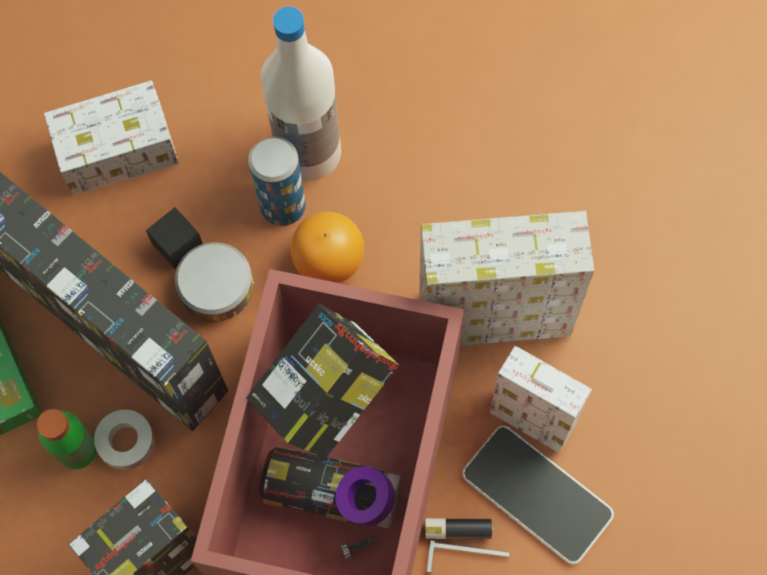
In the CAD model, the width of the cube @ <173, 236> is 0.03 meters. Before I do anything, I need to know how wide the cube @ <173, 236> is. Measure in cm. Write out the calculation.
Physical size: about 3.0 cm (as stated)
Answer: 3.0 cm
